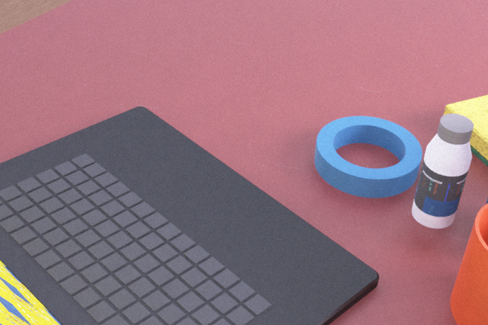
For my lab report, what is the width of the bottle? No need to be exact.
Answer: 4 centimetres
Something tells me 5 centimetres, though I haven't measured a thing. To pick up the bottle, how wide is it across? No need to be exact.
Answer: 4 centimetres
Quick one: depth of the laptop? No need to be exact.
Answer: 60 centimetres
